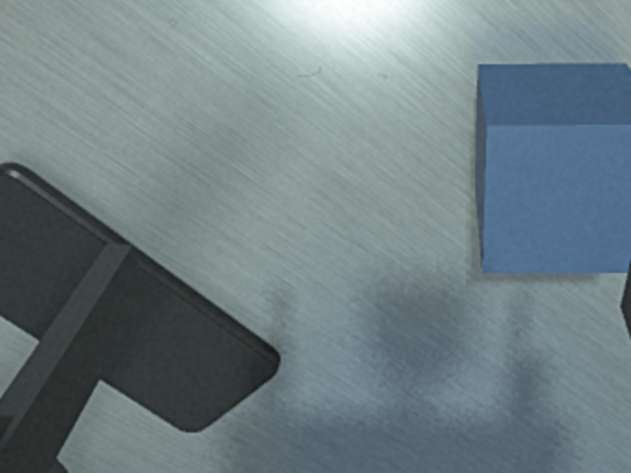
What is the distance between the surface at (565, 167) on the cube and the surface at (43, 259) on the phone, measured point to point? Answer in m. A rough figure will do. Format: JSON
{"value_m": 0.22}

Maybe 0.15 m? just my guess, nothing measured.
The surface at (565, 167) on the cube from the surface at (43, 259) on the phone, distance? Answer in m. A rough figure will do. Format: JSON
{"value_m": 0.22}

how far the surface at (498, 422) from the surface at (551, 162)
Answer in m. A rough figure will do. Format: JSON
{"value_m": 0.18}

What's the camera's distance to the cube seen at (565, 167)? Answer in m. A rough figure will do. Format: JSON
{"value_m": 0.19}

